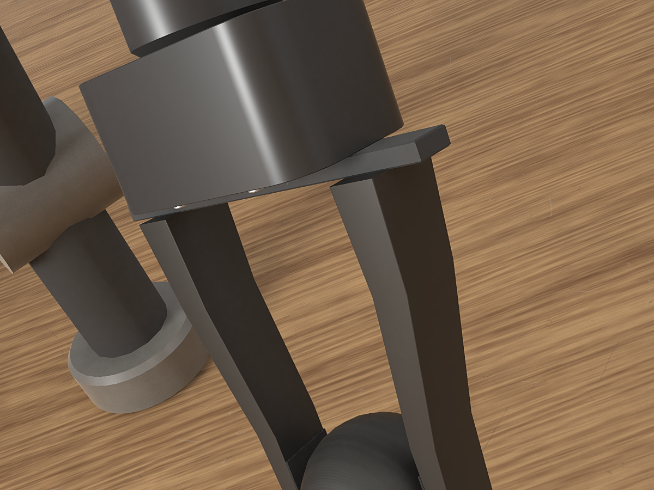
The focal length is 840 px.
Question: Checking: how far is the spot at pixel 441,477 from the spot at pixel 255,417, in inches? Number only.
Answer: 2.9

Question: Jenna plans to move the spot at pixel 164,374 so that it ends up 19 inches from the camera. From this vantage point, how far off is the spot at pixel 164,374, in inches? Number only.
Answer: 20.6

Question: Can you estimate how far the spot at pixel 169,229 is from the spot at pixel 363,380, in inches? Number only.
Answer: 9.6

